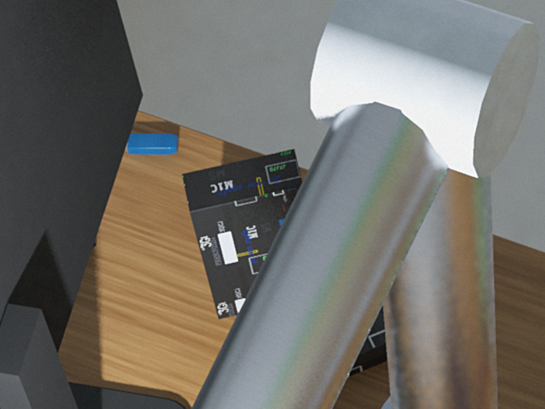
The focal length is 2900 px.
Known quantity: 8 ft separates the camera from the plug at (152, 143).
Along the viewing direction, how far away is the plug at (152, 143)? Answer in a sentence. Measured from the camera, the plug at (152, 143) is 8 ft away.
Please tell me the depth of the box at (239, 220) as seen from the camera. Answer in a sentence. The box at (239, 220) is at a depth of 7.3 ft.
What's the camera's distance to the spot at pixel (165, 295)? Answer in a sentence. Measured from the camera, the spot at pixel (165, 295) is 7.8 ft away.
